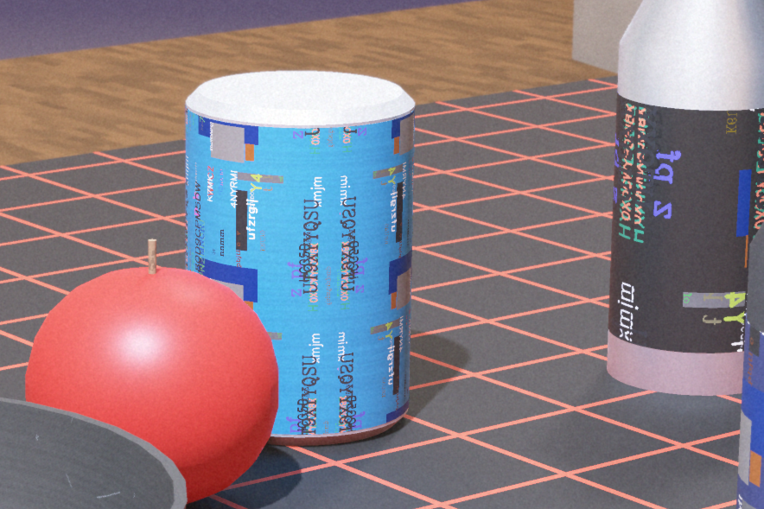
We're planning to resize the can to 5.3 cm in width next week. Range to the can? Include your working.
Physical span ≈ 7.3 cm
Edges: (186, 258), (411, 258)
Span in pixels = 411 - 186 = 225 px
Focal length ≈ 3190 px
Distance from the camera = focal length * physical span / span in pixels = 3190 * 7.3 / 225 = 103.5 cm
